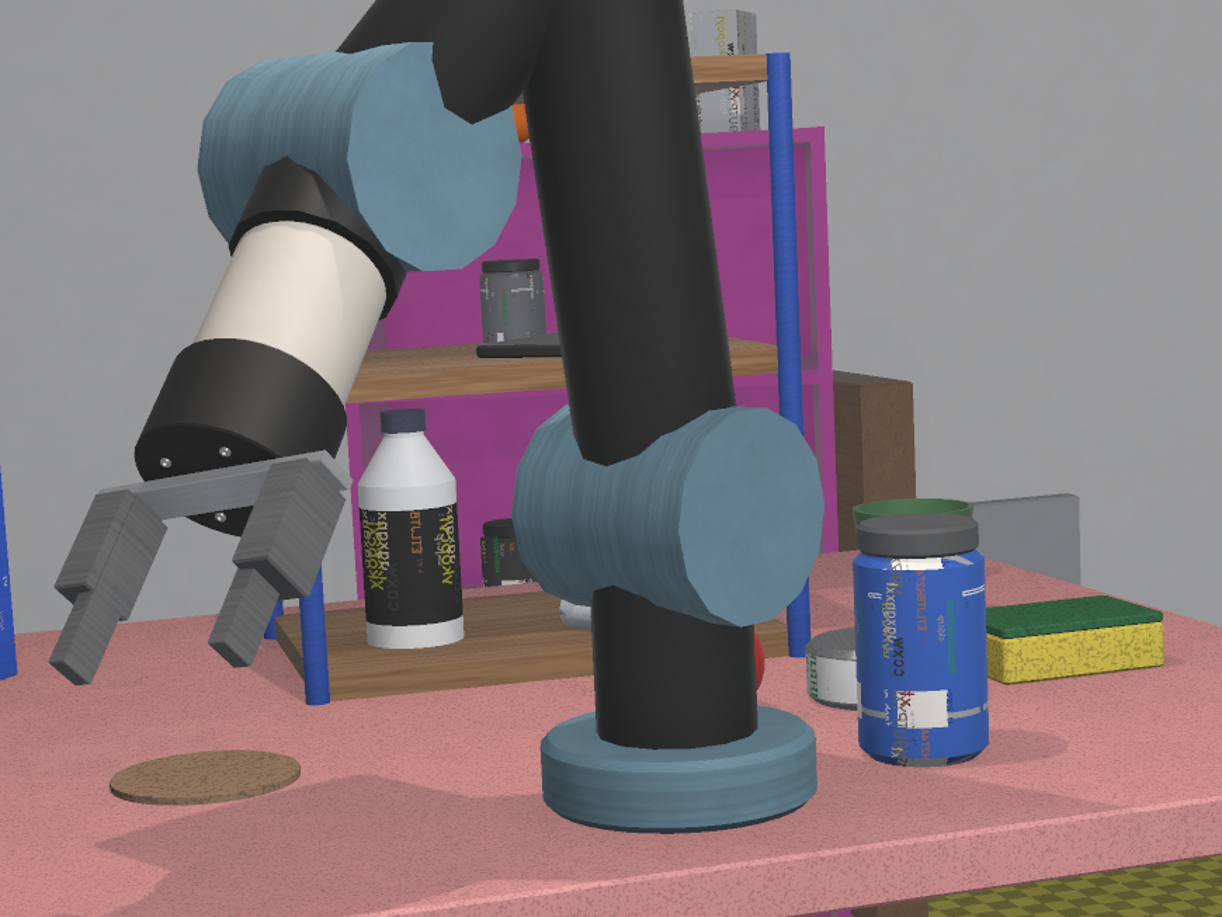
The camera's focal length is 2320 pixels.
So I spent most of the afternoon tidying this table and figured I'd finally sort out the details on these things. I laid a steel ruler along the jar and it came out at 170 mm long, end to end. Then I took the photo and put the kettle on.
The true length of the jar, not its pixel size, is 170 mm.
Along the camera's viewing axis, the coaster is 1626 mm out.
